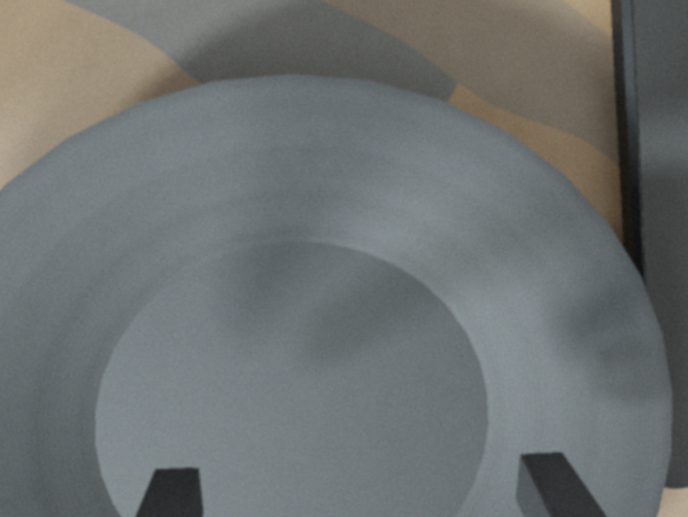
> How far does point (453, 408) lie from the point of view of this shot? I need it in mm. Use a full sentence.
The z-distance from the camera to point (453, 408) is 175mm.
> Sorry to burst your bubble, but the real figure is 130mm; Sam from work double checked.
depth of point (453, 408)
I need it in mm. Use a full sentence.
Point (453, 408) is at a depth of 130mm.
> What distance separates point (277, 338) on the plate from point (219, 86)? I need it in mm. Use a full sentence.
Taking depth into account, point (277, 338) on the plate and point (219, 86) are 50mm apart.
